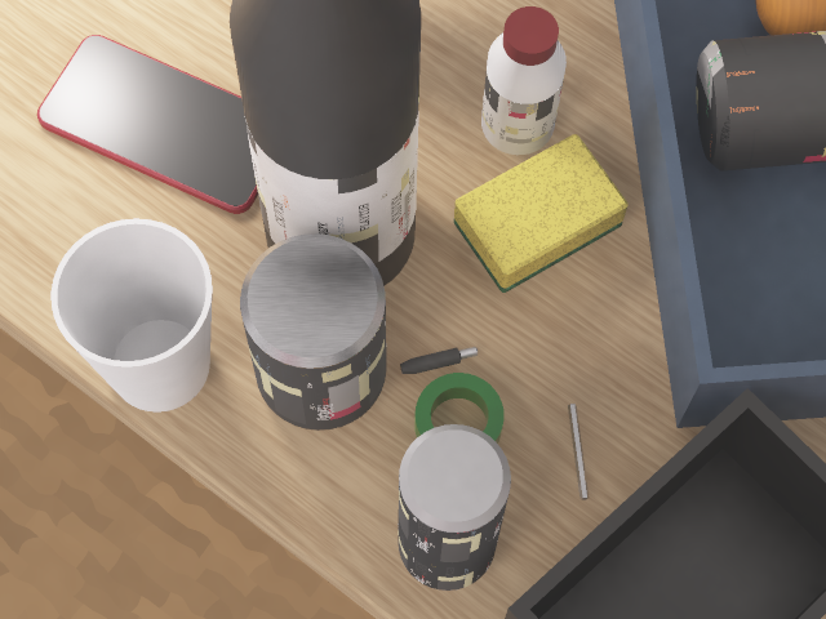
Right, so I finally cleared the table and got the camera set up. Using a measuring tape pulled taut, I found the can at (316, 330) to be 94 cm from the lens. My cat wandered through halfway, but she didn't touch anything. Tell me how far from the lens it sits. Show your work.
Depth = 94.0 cm, as given
There's nothing to calculate: the depth is 94.0 cm.
